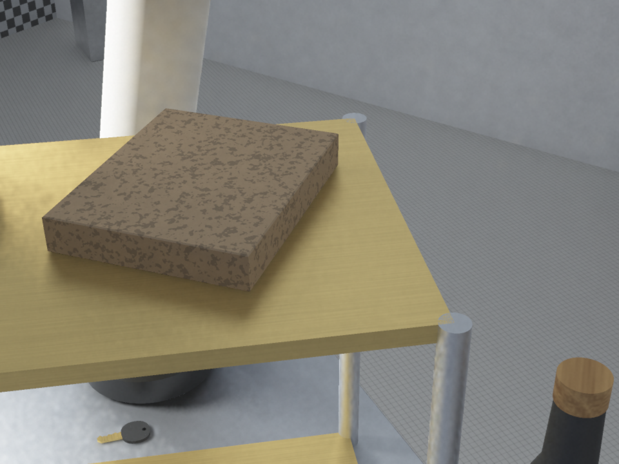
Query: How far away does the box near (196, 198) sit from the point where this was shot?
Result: 58 cm
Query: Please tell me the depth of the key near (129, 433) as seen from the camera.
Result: 91.2 cm
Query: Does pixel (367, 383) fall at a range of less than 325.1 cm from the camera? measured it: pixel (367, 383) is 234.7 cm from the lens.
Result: Yep
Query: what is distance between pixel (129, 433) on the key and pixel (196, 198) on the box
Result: 40.6 cm
